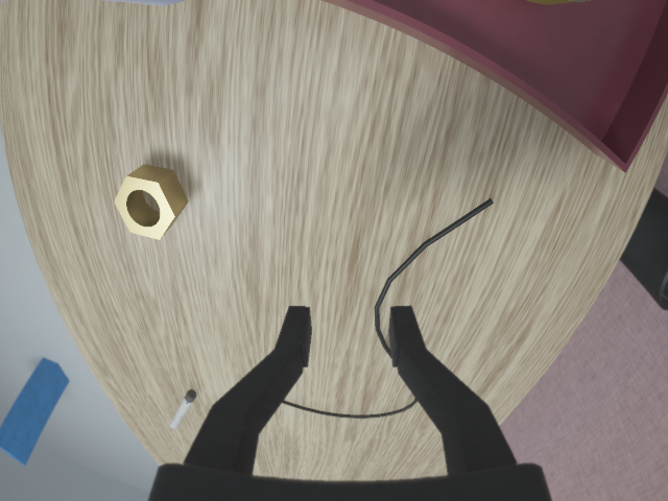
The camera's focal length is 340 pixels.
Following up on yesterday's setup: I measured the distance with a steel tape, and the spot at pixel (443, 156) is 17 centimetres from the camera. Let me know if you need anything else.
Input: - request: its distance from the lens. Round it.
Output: 17 centimetres
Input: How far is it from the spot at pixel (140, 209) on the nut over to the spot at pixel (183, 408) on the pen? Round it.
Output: 24 centimetres
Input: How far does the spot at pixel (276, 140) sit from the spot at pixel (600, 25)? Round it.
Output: 19 centimetres
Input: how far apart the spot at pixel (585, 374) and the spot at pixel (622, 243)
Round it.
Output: 30 centimetres
